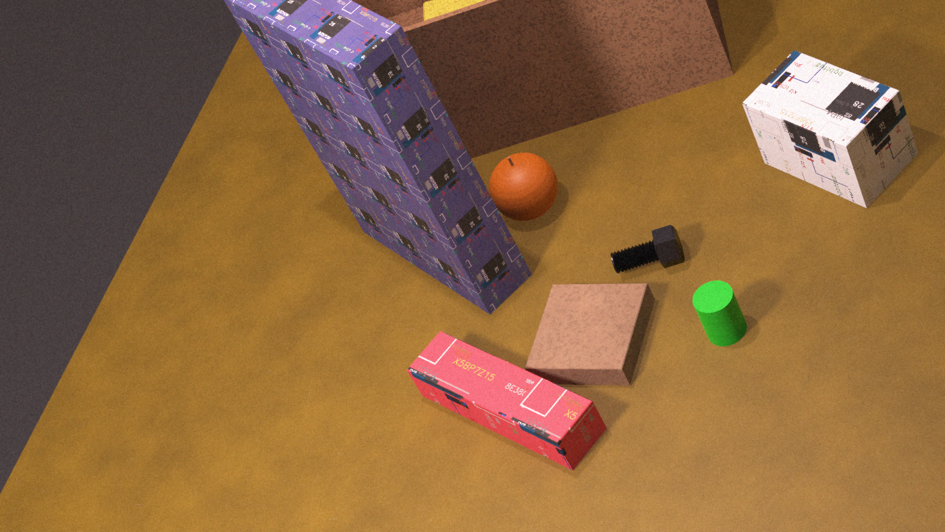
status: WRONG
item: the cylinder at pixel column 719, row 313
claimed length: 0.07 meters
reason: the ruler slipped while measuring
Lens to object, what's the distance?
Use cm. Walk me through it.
Real span ≈ 5.6 cm
Edge pixels: (706, 282), (733, 343)
Span in the image = √((733 - 706)² + (343 - 282)²) = 67 px
Focal length ≈ 1980 px
Distance from the camera = focal length · real span / span in the image = 1980 · 5.6 / 67 = 165.5 cm
